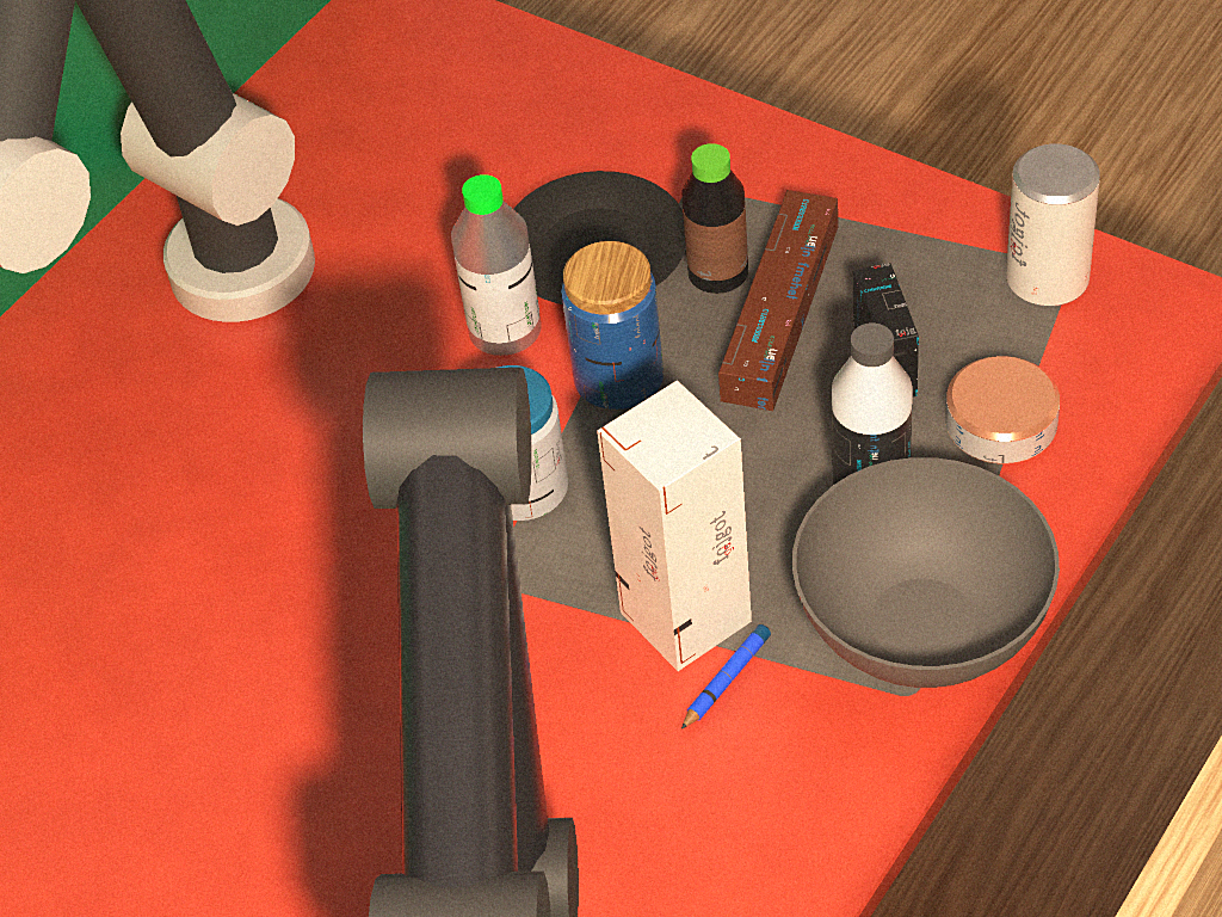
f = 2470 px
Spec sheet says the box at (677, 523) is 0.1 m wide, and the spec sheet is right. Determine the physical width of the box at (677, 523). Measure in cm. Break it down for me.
Real size ≈ 10.0 cm (from the question)
Answer: 10.0 cm
